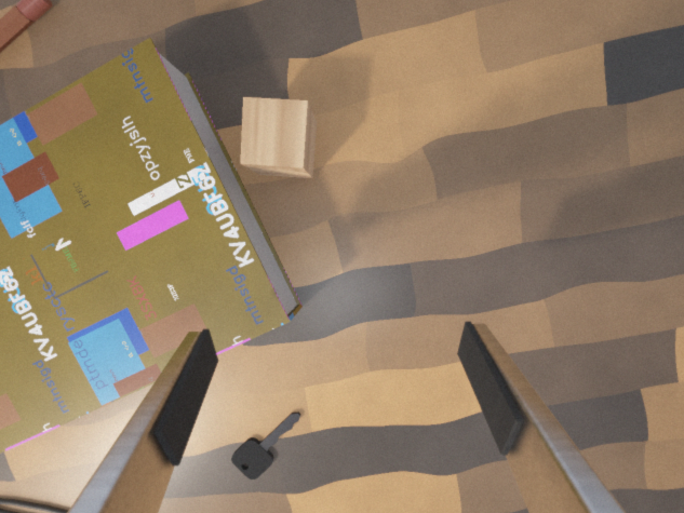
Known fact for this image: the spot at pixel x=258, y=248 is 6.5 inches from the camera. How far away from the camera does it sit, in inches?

6.5

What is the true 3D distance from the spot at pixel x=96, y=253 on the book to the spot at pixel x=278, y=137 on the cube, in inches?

4.1

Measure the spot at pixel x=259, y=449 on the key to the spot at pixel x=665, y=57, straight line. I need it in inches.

11.8

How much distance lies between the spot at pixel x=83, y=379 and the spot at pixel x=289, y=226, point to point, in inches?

5.1

